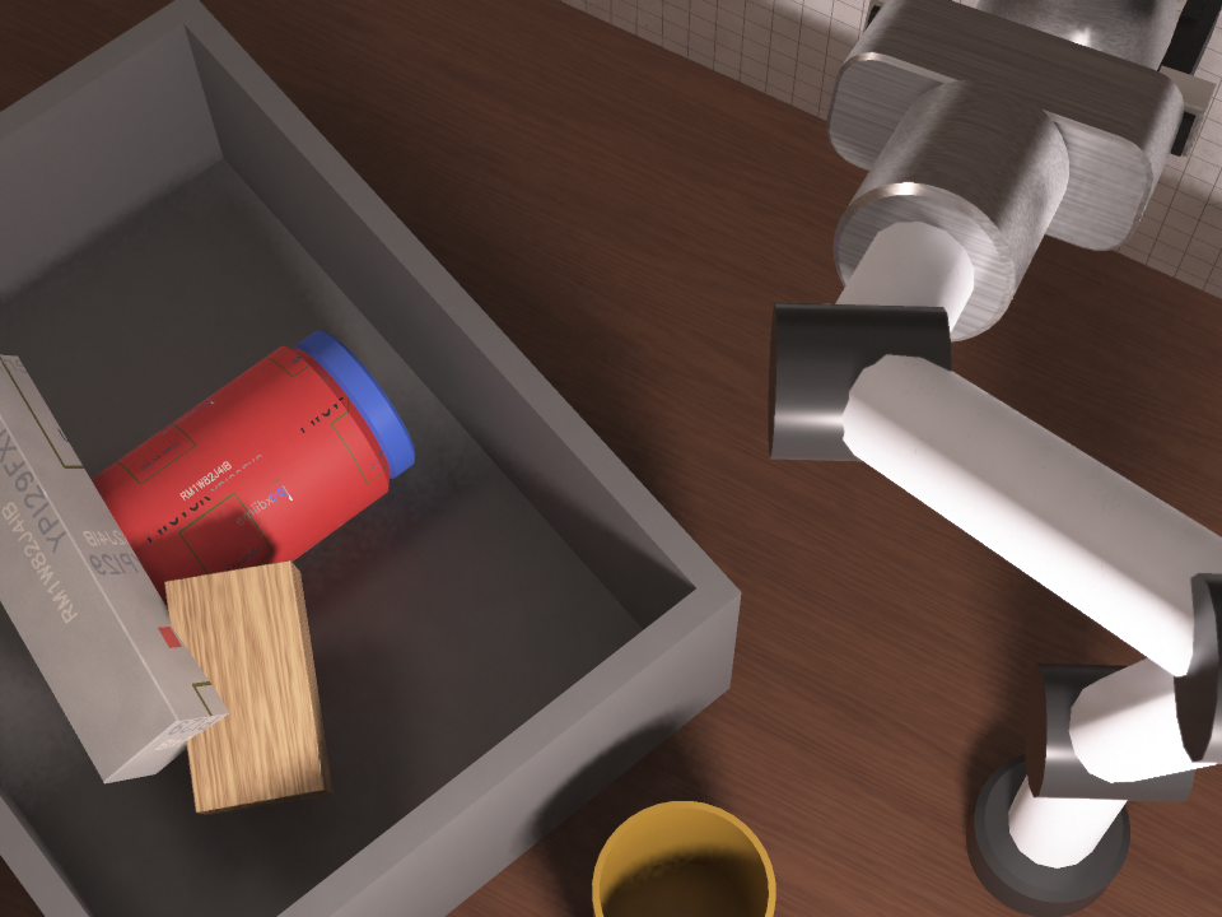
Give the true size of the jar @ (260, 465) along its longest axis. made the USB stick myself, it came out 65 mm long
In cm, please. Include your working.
Distance ~ 101.5 cm
Edges: (138, 557), (380, 388)
Size in the image = sqrt((380 - 138)**2 + (557 - 388)**2) = 295 px
Focal length ~ 2270 px
Real size = distance * size in the image / focal length = 101.5 * 295 / 2270 = 13.2 cm
